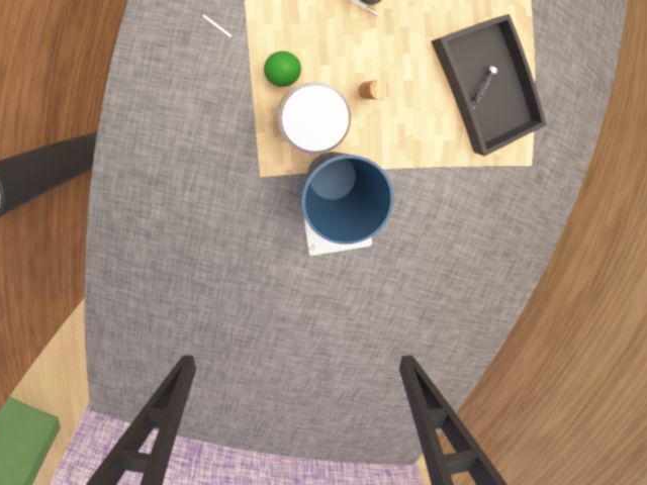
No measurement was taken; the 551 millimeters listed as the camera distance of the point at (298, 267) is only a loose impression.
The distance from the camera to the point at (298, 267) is 502 millimeters.
